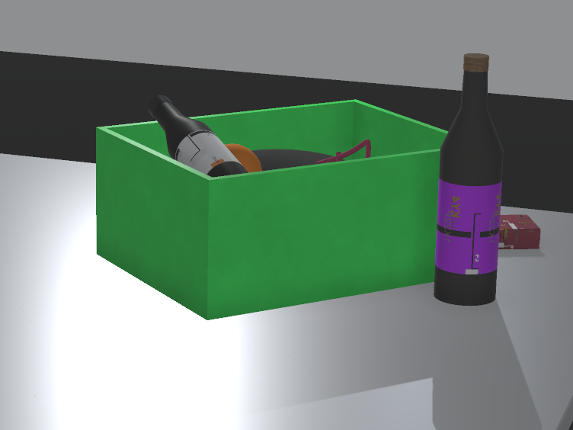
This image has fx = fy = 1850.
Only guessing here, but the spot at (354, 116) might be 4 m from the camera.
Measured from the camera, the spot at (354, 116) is 2.57 m away.
